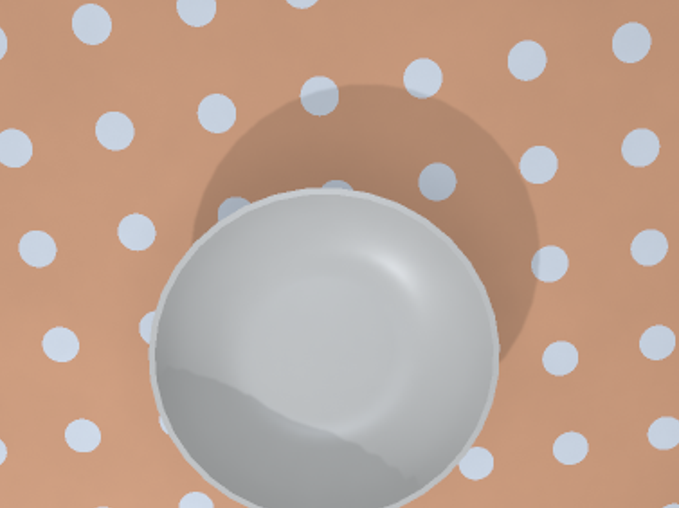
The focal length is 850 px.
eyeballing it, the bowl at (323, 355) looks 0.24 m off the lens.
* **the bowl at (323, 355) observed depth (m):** 0.437
